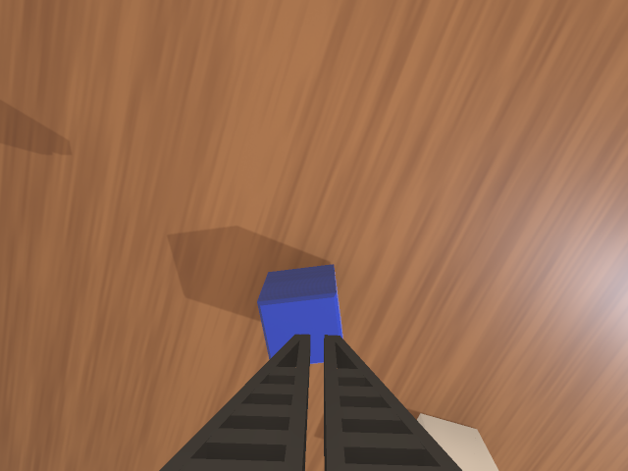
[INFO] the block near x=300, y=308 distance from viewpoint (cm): 15
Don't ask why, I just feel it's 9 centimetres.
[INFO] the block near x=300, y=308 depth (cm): 15
